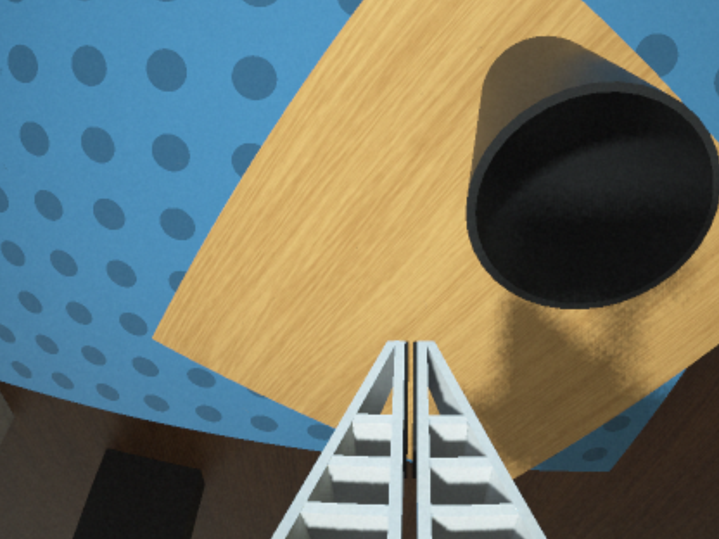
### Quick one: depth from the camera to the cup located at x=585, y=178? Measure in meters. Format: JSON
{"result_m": 0.217}

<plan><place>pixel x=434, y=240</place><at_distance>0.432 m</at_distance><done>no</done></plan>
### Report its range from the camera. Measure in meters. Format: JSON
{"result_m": 0.283}

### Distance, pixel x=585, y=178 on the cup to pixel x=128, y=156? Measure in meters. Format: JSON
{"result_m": 0.226}

